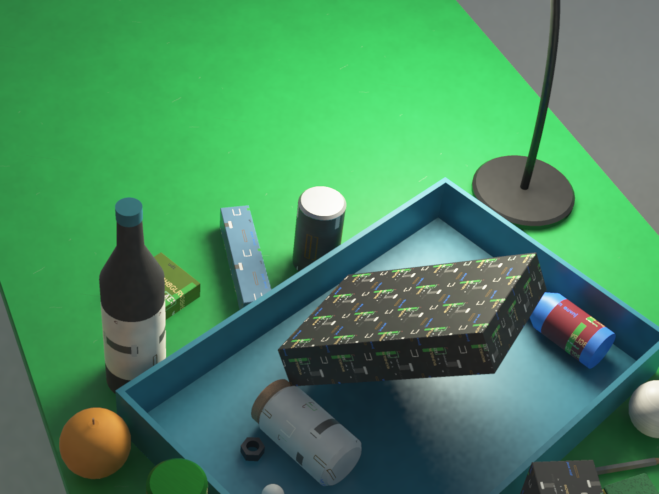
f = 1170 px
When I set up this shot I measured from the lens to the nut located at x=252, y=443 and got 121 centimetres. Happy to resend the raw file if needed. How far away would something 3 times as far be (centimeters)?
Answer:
363 centimetres
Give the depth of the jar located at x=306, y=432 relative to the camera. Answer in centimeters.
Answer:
117 centimetres
